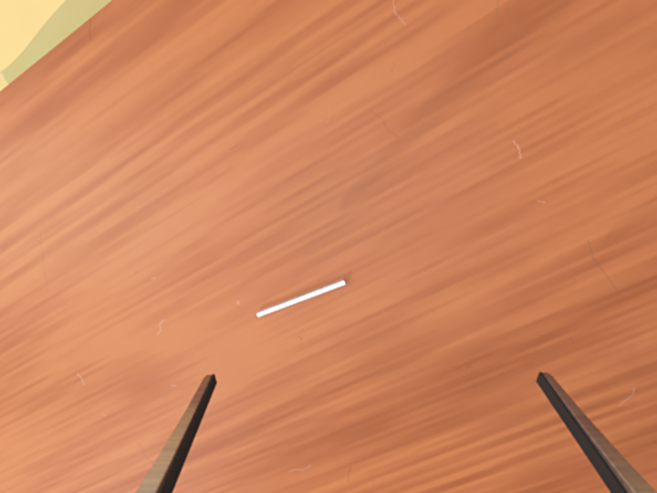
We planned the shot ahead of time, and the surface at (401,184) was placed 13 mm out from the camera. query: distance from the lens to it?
I think there's been a mix-up: it looks like 13.1 cm, not 13 mm.

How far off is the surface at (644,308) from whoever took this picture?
12.7 cm

